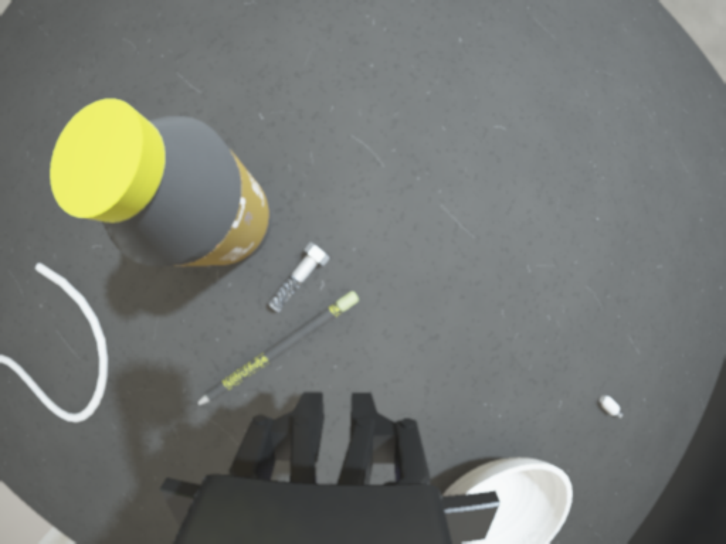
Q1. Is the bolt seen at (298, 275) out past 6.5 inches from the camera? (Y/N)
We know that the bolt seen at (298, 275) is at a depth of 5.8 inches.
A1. N.

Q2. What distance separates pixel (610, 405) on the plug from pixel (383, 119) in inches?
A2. 8.5

